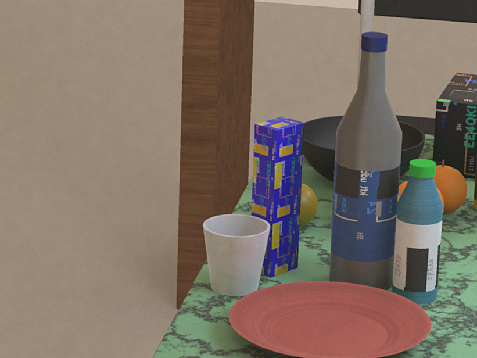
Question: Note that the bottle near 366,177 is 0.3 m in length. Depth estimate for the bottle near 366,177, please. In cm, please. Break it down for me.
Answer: Physical size ≈ 30.0 cm, as given
Opposite edges: (361, 284), (374, 32)
Size in pixels = √((374 - 361)² + (284 - 32)²) = 252 px
Focal length ≈ 1840 px
Depth = focal length × physical size / size in pixels = 1840 × 30.0 / 252 = 219.0 cm
